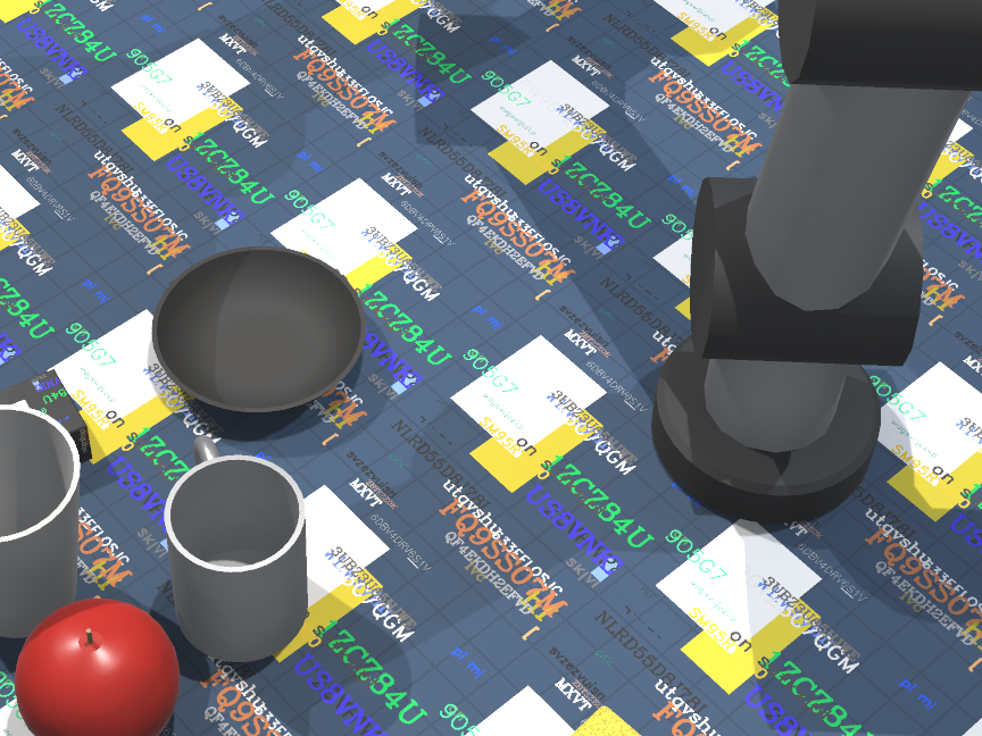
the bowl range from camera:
125.4 cm
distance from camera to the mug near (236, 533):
114.3 cm
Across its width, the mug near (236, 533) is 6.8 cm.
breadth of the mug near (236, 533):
6.8 cm
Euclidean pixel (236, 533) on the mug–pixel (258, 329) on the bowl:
15.4 cm
